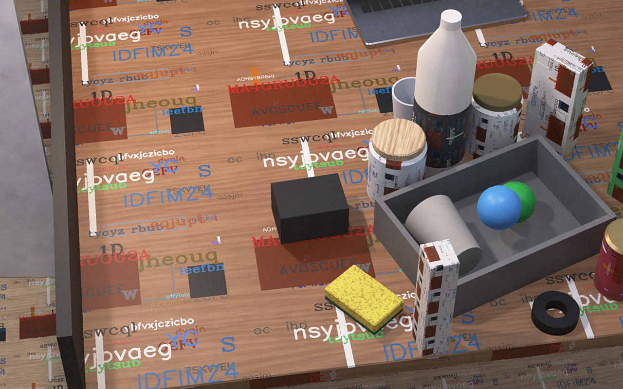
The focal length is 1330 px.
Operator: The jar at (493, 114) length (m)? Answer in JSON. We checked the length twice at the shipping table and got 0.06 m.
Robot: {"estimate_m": 0.06}
